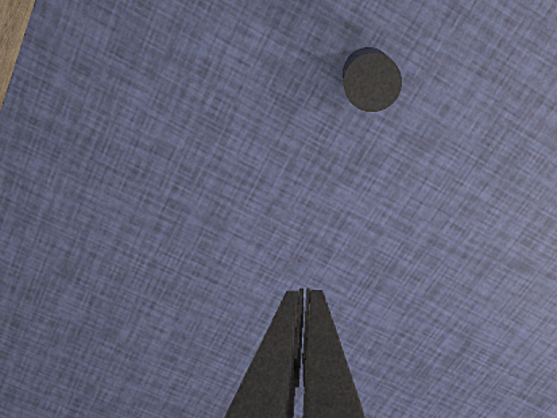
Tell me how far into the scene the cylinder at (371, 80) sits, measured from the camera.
39.8 cm.
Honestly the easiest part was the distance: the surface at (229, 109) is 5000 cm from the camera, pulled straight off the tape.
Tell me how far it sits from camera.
5000 cm can't be right. It looks like about 49.6 cm.
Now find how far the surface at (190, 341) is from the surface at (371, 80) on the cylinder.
41.1 cm.
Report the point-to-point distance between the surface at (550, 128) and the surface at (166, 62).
41.2 cm.
